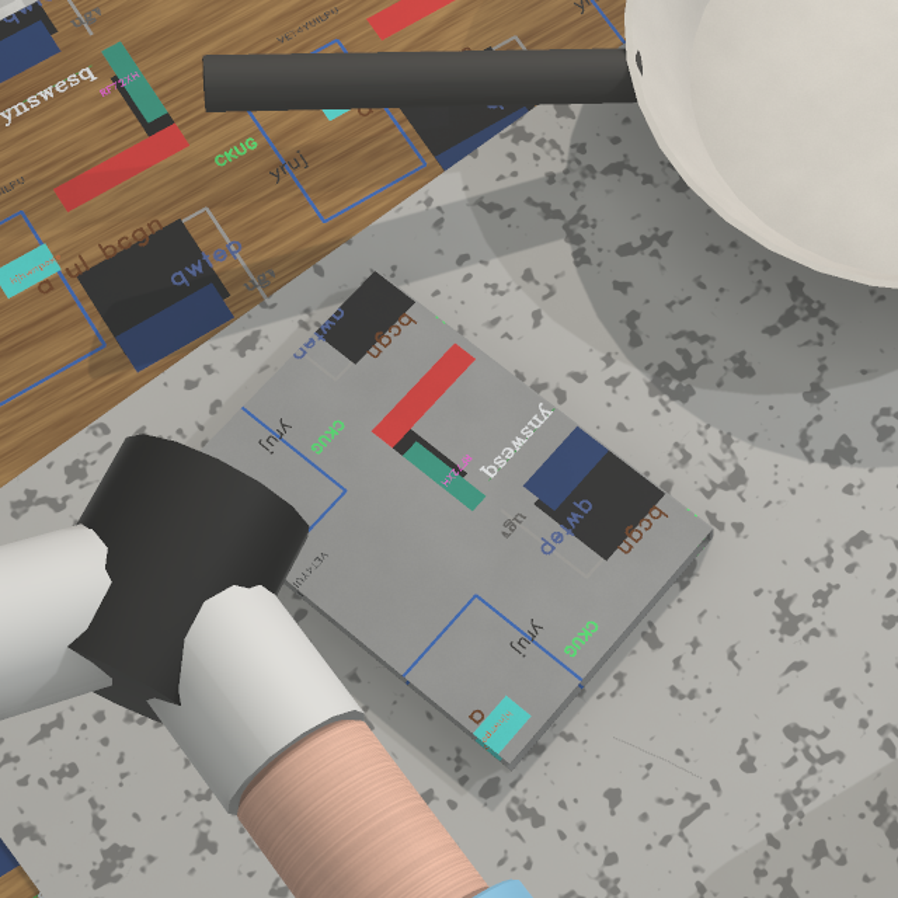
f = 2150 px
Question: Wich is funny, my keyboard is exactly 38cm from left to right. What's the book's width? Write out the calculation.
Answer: Depth ≈ 82.6 cm
Edge pixels: (342, 632), (538, 395)
Span in the image = sqrt((538 - 342)^2 + (632 - 395)^2) = 308 px
Real span = depth * span in the image / focal length = 82.6 * 308 / 2150 = 11.8 cm
